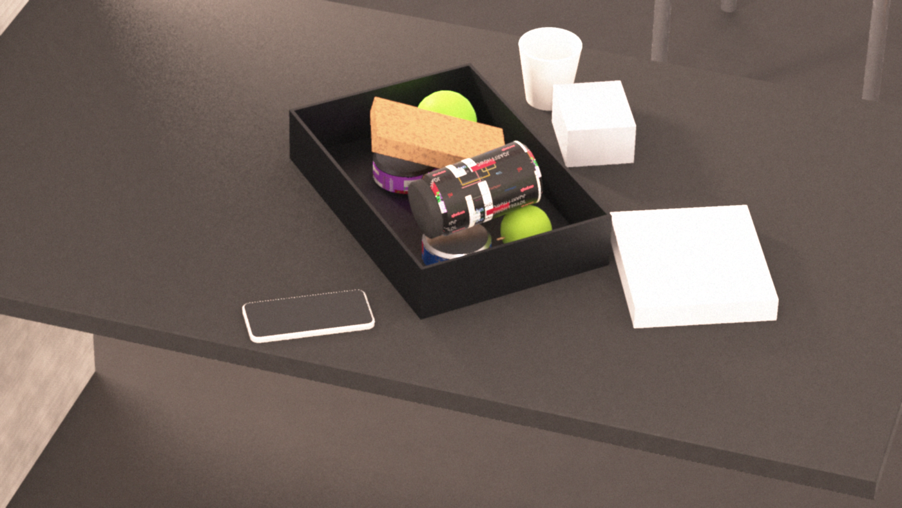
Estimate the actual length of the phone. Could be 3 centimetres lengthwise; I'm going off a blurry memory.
around 15 centimetres
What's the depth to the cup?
around 416 centimetres
